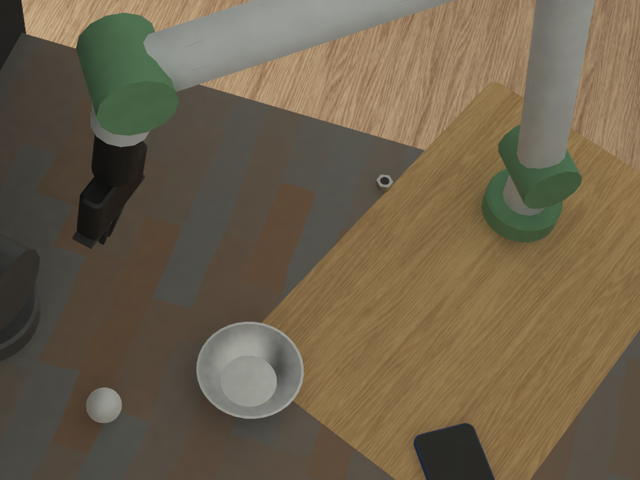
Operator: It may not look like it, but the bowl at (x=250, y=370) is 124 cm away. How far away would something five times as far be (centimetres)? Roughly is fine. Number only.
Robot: 620
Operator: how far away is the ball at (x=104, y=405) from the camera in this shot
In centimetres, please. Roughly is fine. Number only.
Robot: 117
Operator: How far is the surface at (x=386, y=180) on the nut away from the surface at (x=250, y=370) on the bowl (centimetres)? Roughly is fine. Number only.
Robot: 29
